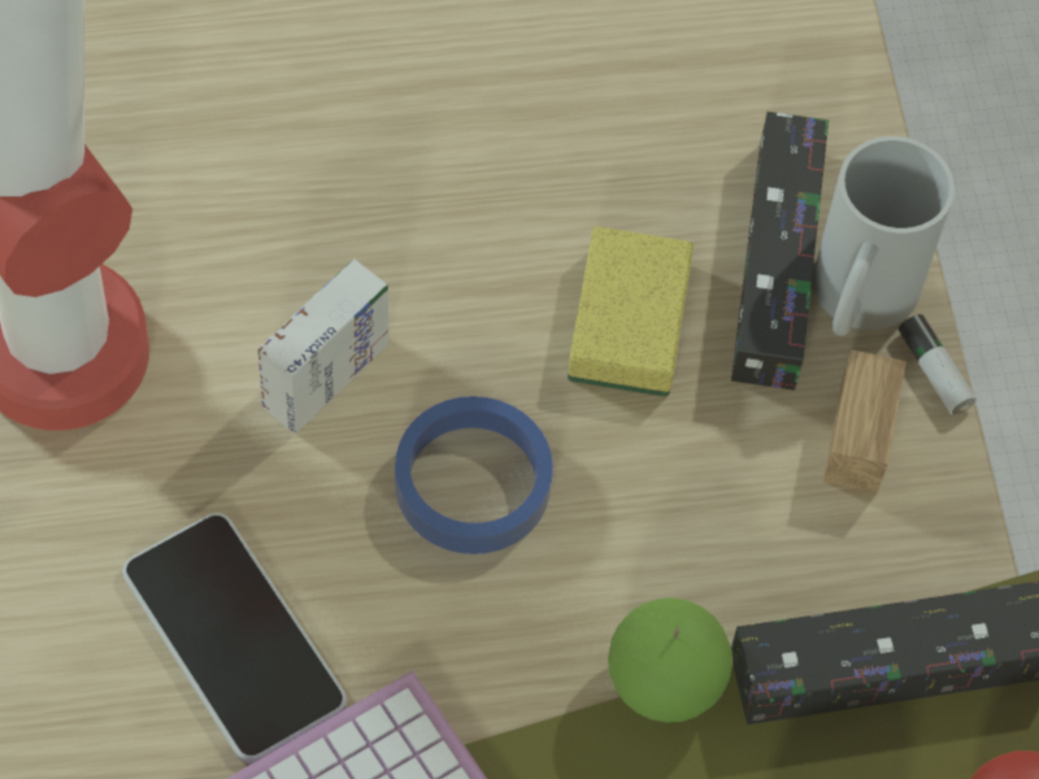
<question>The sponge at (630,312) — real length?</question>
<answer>0.3 ft</answer>
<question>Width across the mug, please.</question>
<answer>0.2 ft</answer>
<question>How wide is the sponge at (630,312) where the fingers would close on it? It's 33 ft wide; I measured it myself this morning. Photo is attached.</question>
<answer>Roughly 0.2 ft. The 33 ft figure must have the wrong number or unit.</answer>
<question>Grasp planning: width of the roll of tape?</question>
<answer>0.3 ft</answer>
